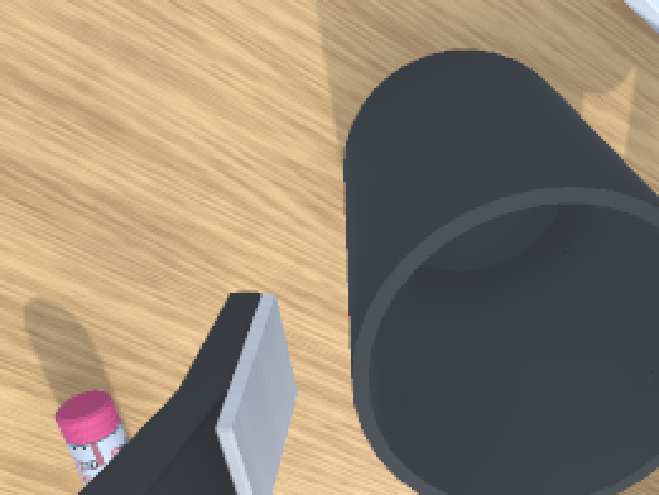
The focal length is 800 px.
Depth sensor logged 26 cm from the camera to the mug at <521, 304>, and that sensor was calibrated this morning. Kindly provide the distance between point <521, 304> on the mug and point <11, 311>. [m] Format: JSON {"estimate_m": 0.173}
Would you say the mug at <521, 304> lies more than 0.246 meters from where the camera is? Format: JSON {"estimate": true}
